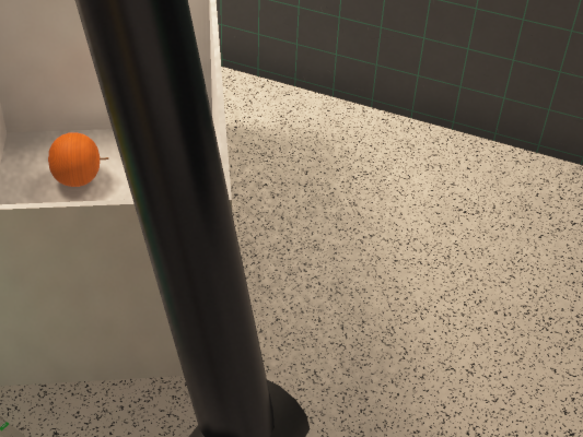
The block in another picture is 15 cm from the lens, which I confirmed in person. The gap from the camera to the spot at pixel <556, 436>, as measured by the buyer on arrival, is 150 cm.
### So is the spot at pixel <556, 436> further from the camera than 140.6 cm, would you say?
Yes.

